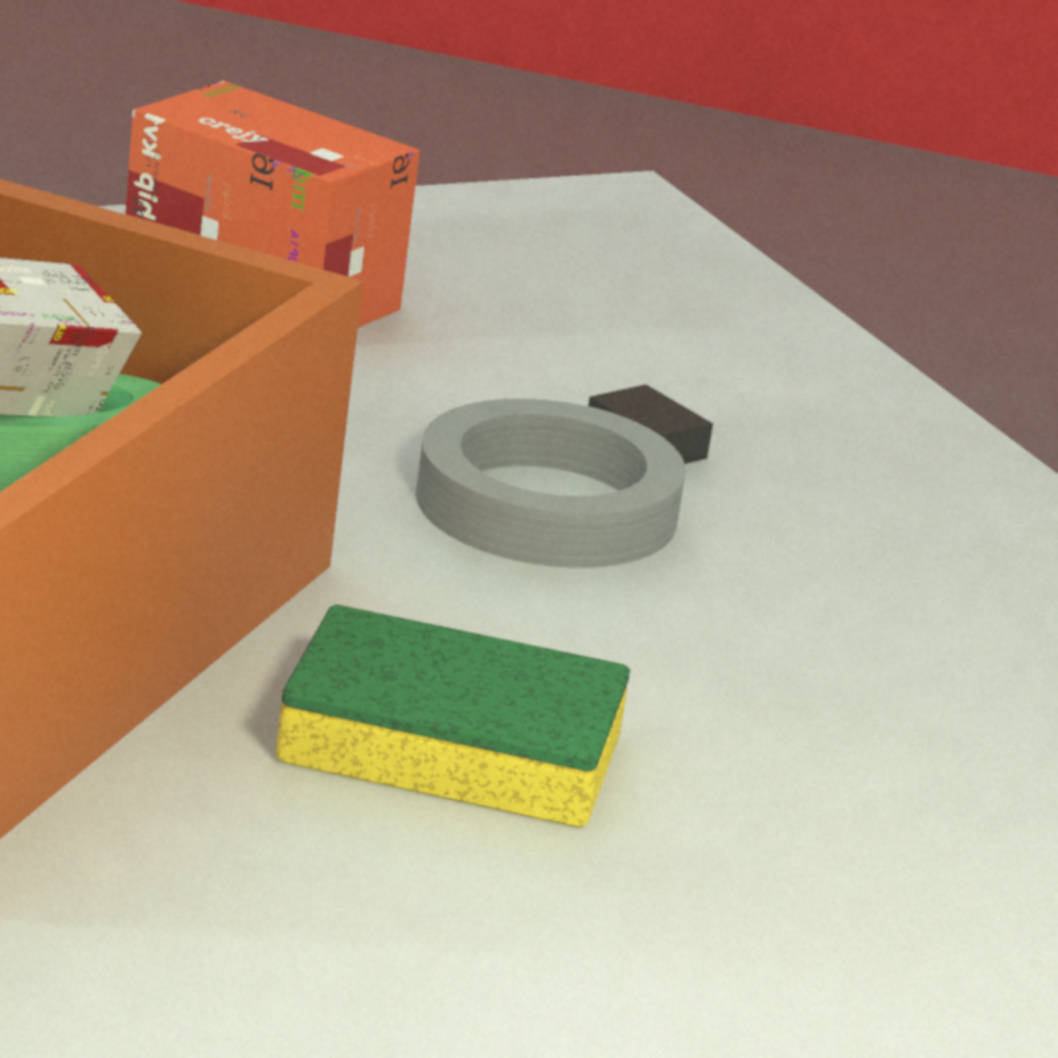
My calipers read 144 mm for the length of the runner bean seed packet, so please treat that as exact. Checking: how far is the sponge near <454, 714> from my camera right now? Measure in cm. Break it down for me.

Physical span ≈ 11.4 cm
Edges: (289, 679), (614, 748)
Span in the image = √((614 − 289)² + (748 − 679)²) = 332 px
Focal length ≈ 3350 px
Distance = focal length × physical span ÷ span in the image = 3350 × 11.4 ÷ 332 = 115.0 cm
